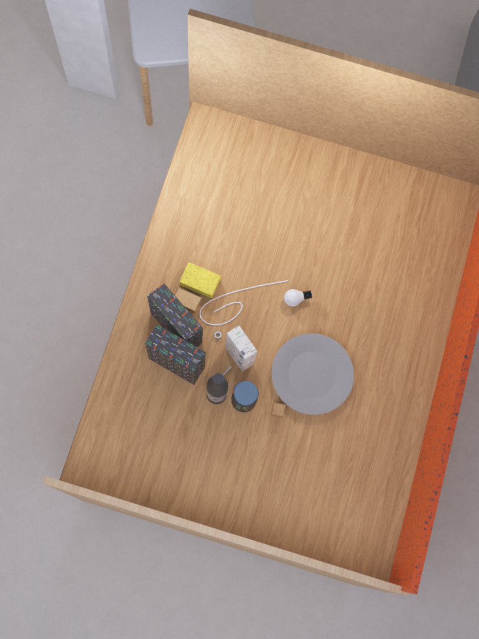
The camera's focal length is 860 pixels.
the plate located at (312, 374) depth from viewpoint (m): 2.52
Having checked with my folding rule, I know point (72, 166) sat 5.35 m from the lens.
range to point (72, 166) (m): 5.35
